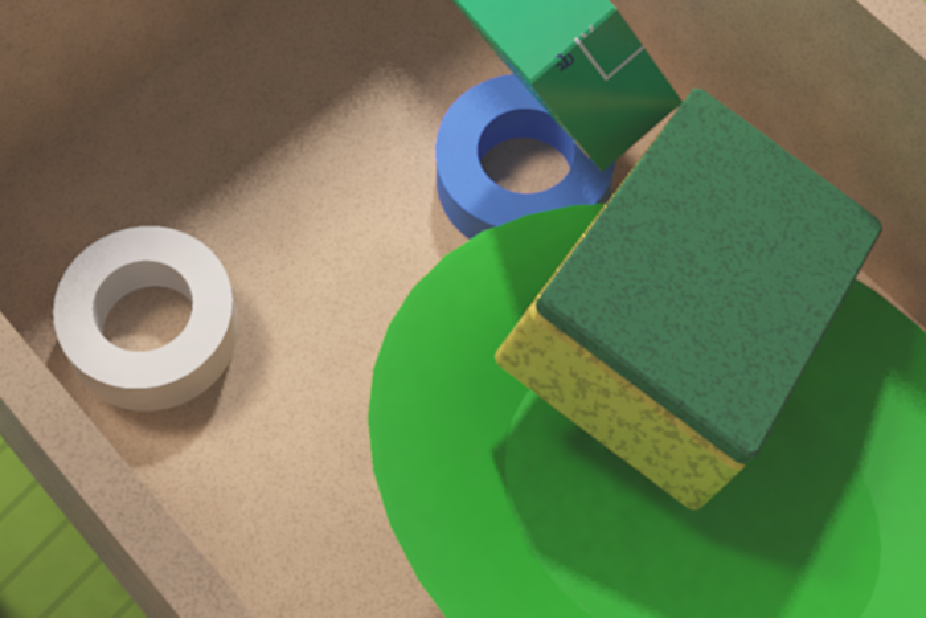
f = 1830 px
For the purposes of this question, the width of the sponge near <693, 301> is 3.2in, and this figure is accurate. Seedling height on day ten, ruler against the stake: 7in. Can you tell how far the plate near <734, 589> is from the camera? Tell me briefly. That's 22.9in.
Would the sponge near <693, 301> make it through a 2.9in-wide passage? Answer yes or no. No
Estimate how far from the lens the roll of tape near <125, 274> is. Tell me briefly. Depth: 28in.
